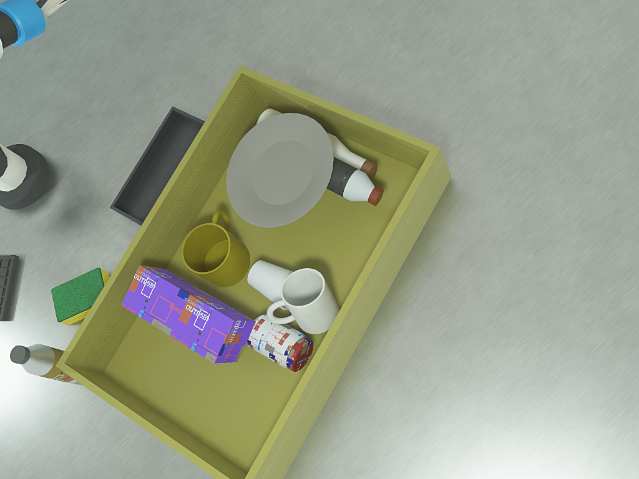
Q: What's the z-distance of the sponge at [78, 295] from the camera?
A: Approximately 1.42 m.
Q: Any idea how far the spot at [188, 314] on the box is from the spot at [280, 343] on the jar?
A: Approximately 0.15 m.
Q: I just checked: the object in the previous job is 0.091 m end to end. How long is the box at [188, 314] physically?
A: Approximately 0.21 m.
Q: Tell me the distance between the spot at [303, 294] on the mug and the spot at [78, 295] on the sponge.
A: Approximately 0.44 m.
